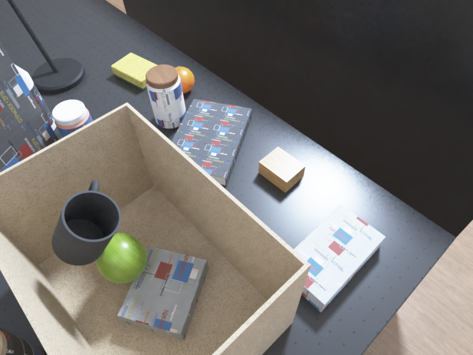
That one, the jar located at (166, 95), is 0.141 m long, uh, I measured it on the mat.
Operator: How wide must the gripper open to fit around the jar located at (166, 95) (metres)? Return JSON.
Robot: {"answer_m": 0.072}
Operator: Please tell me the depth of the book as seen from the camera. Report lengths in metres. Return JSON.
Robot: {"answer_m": 0.801}
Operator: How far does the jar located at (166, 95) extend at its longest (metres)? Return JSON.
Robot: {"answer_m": 0.141}
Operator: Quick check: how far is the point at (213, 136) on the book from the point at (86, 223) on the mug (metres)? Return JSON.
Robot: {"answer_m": 0.34}
